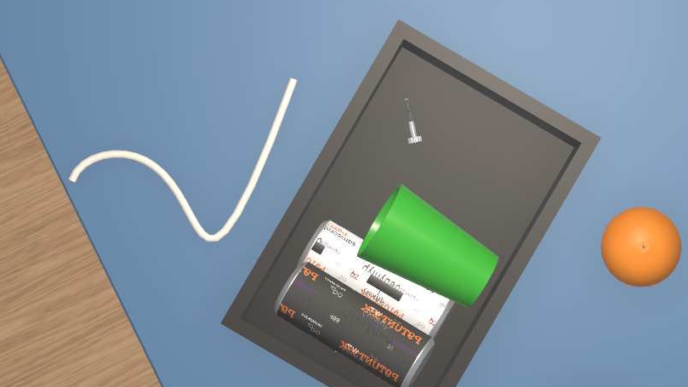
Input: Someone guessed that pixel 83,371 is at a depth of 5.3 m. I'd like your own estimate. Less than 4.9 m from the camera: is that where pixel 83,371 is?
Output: yes
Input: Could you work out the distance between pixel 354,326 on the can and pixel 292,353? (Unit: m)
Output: 0.06 m
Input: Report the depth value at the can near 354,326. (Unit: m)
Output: 3.19 m
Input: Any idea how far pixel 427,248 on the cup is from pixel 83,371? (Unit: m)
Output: 0.99 m
